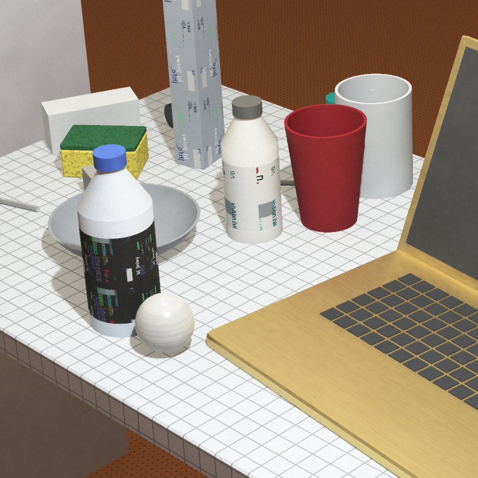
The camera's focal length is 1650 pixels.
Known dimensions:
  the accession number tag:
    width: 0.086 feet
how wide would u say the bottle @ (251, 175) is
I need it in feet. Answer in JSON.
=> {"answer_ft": 0.2}
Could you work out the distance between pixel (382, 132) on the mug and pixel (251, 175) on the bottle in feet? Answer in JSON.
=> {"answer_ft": 0.5}
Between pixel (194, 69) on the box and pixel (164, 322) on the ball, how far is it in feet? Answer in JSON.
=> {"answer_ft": 1.3}
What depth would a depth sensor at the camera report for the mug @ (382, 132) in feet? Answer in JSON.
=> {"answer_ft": 5.6}
